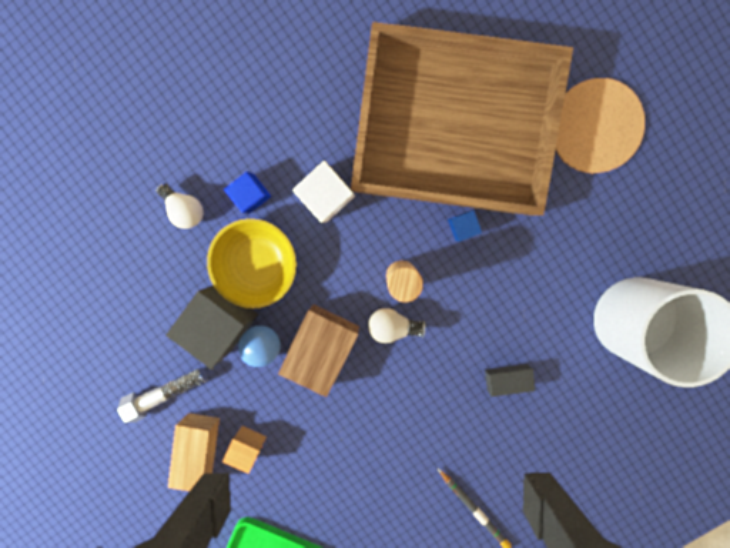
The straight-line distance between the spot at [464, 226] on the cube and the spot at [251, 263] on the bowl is 8.3 in.
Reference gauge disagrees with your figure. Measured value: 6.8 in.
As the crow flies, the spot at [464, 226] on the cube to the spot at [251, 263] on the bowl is 6.8 in.
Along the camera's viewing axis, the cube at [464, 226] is 13.7 in out.
